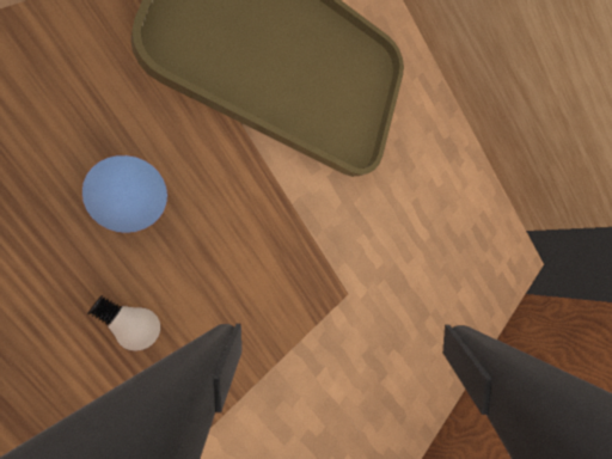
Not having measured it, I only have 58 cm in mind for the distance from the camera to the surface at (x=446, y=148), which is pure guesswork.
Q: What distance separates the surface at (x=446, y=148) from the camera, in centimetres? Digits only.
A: 49.8
